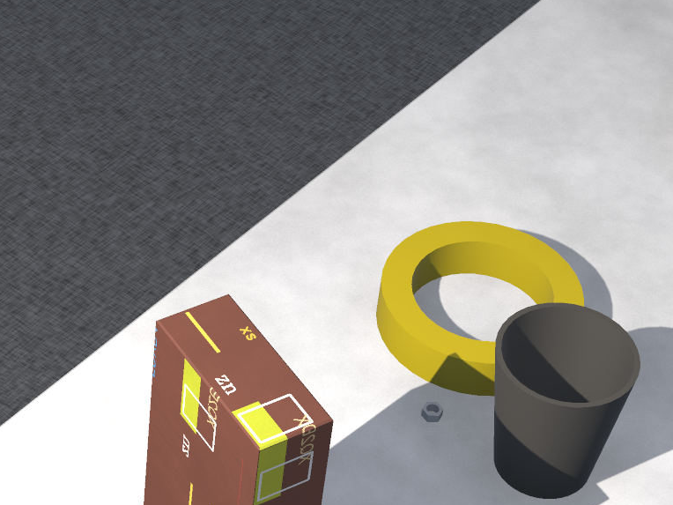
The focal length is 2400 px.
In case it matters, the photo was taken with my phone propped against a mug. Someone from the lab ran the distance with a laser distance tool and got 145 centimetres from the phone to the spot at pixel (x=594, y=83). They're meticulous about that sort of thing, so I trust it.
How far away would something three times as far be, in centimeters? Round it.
435 centimetres.
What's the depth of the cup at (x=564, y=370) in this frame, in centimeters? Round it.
121 centimetres.
